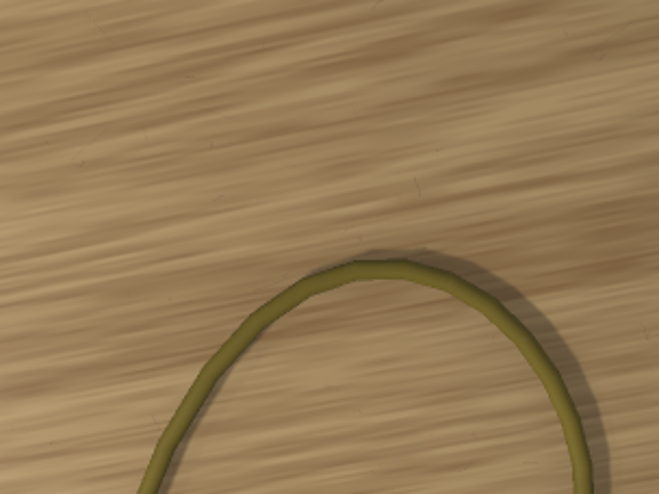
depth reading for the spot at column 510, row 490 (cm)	30.8
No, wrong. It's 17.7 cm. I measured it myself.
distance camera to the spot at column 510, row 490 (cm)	17.7
